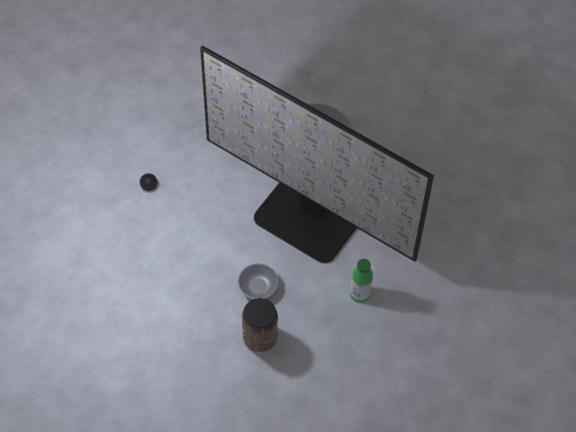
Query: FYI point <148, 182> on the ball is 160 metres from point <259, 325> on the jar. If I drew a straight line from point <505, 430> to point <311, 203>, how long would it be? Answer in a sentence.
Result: The distance is about 0.68 metres.
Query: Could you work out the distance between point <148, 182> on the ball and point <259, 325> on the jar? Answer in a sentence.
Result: That 160 metres doesn't fit this picture. I'd estimate 0.5 metres.
